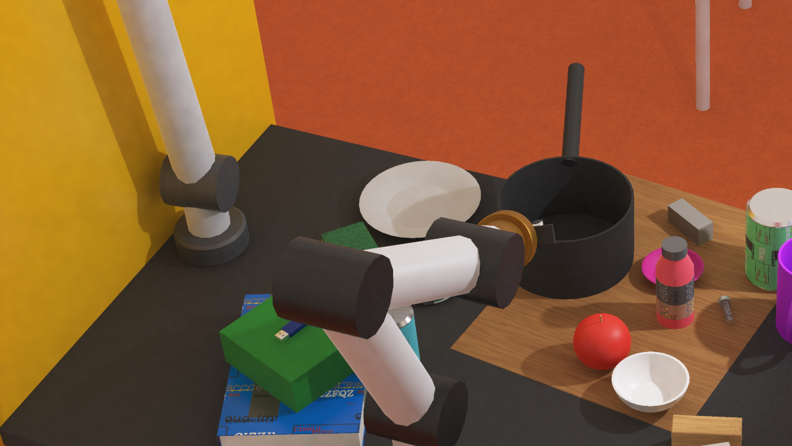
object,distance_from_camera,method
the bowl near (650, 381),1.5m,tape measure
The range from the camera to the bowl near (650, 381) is 1.5m.
